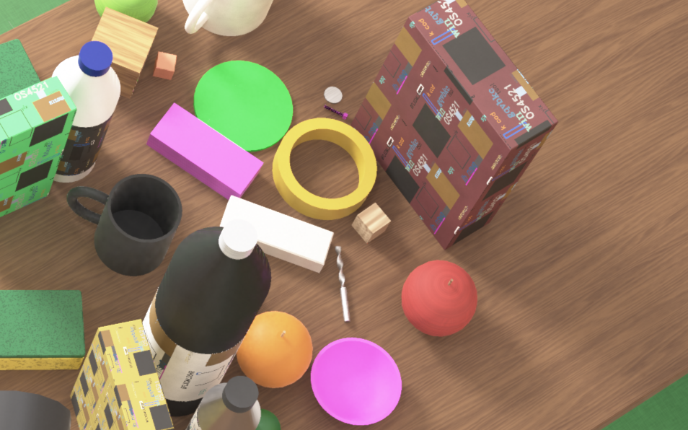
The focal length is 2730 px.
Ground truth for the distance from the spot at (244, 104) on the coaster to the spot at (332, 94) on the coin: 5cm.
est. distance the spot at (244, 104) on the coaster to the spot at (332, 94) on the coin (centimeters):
5
